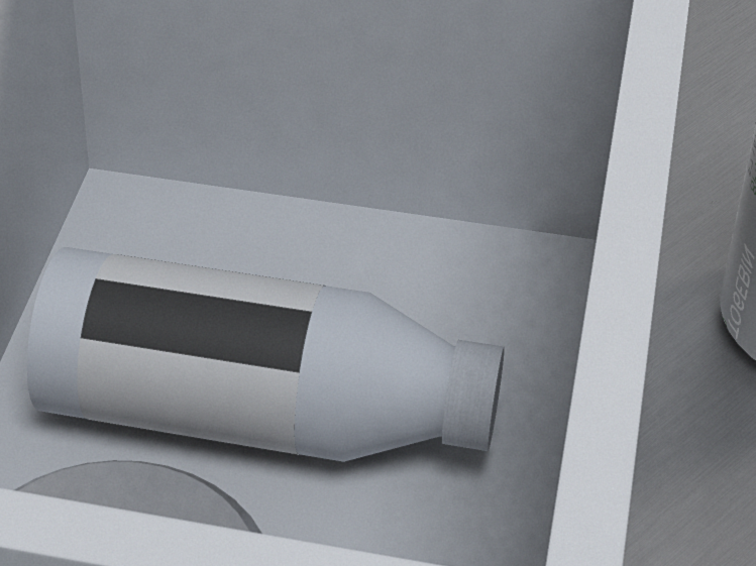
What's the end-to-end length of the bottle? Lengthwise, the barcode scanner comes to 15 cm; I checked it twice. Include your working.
Distance ≈ 53.8 cm
Endpoints: (30, 325), (498, 399)
Apparent size = √((498 − 30)² + (399 − 325)²) = 474 px
Focal length ≈ 1920 px
Physical size = distance × apparent size / focal length = 53.8 × 474 / 1920 = 13.3 cm
